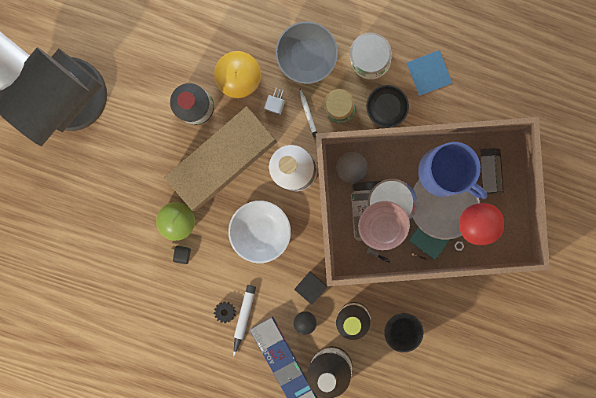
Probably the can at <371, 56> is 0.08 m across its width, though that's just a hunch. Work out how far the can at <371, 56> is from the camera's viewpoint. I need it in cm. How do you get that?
True size ≈ 7.2 cm
Endpoints: (350, 55), (391, 55)
Size in the image = 391 − 350 = 41 px
Focal length ≈ 1630 px
Depth = focal length × true size / size in the image = 1630 × 7.2 / 41 = 286.2 cm
